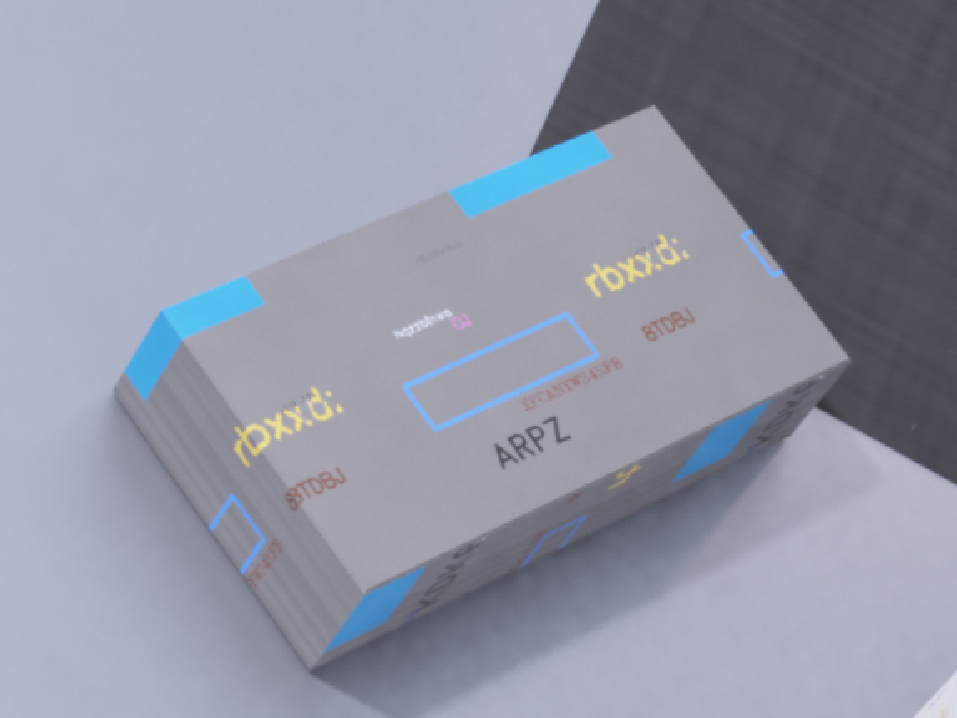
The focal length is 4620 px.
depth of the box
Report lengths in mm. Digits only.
1126

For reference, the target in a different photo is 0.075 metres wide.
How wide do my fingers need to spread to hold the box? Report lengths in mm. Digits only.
92

